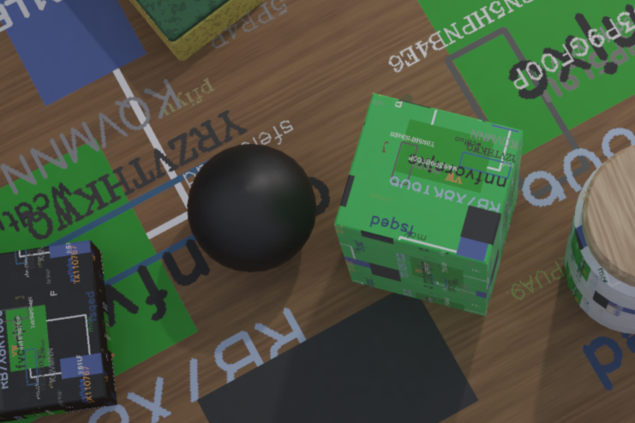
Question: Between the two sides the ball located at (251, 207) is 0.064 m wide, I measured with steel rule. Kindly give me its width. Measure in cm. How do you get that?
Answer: Physical size = 6.4 cm (your figure)
No estimate is needed, so the answer is 6.4 cm.
